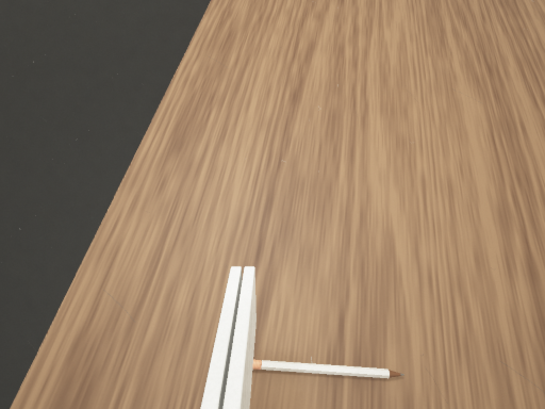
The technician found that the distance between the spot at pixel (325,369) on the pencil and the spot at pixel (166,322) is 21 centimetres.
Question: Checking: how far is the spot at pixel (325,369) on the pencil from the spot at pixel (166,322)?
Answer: 21 centimetres

